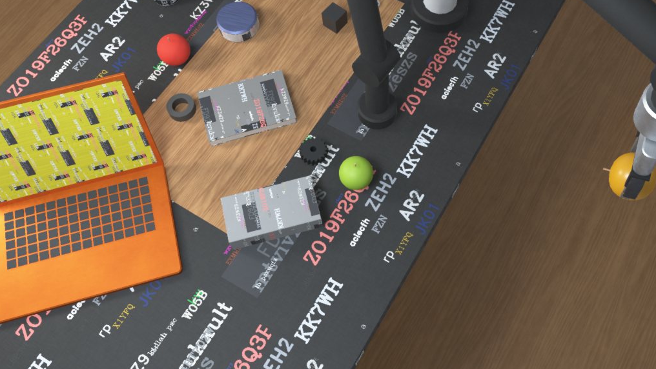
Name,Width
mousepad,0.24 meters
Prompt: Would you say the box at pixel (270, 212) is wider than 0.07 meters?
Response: Yes

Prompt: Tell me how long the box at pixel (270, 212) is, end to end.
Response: Around 0.17 meters

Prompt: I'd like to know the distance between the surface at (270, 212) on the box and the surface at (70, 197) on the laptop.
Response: Around 0.38 meters

